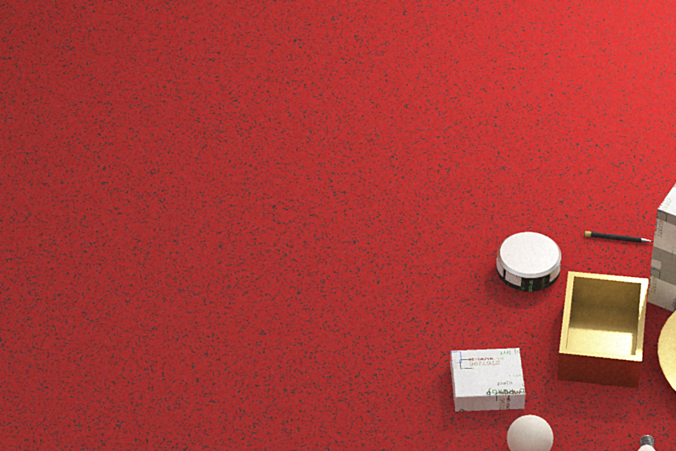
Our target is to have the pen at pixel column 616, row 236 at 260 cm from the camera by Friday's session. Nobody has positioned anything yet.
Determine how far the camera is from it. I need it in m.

It's 3.29 m away.

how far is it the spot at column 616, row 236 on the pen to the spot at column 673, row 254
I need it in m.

Straight line: 0.17 m.

